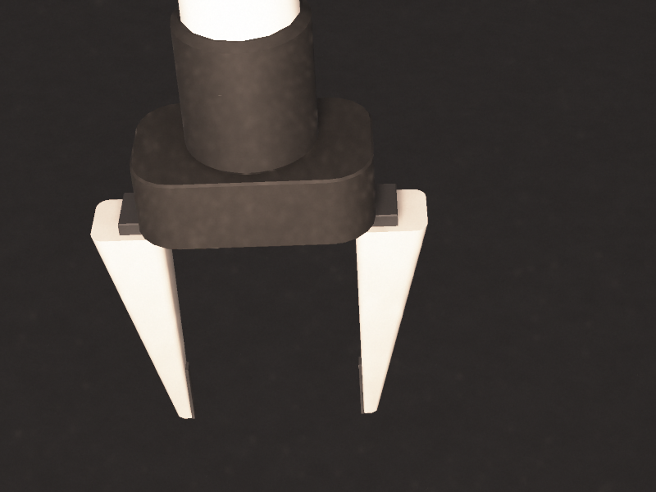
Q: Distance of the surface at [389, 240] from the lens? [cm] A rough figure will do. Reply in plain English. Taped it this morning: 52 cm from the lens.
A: It's 52 cm.
